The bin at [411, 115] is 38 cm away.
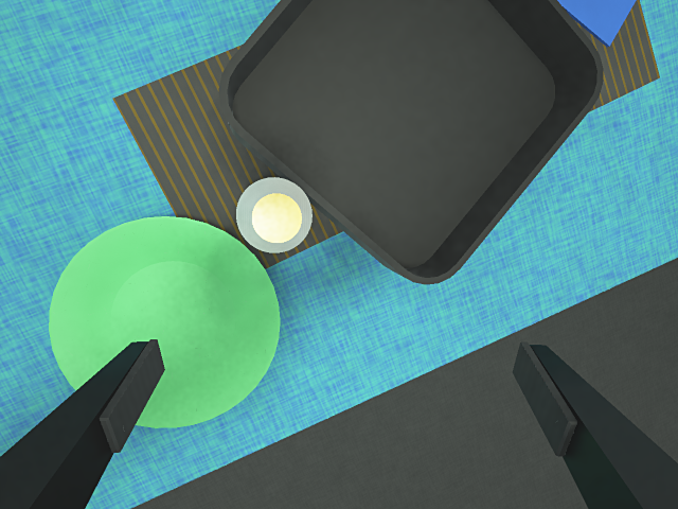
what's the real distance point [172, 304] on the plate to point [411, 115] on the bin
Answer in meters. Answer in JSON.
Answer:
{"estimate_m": 0.281}
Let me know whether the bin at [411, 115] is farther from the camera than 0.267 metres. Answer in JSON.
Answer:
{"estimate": true}
